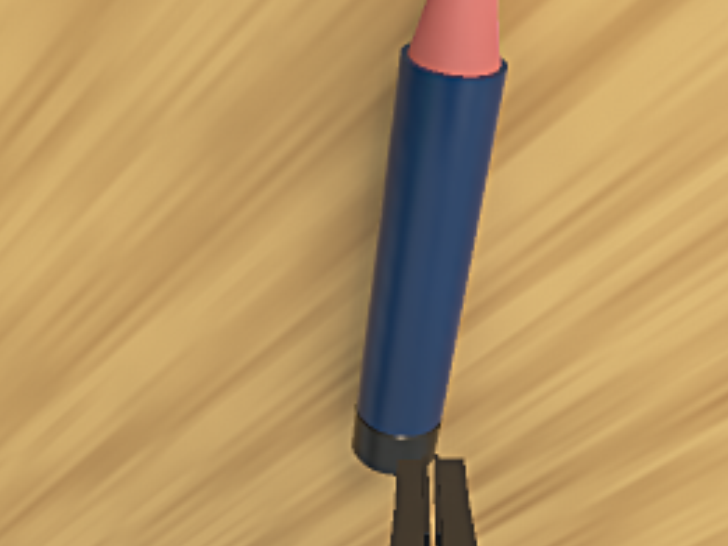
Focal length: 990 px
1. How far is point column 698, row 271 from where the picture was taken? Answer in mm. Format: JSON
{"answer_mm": 192}
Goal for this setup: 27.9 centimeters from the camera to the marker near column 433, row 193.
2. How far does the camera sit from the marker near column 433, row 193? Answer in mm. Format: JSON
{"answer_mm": 173}
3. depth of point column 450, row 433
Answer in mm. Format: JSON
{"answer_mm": 223}
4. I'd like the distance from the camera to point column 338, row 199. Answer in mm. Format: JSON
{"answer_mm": 198}
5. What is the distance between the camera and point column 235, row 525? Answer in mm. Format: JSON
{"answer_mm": 251}
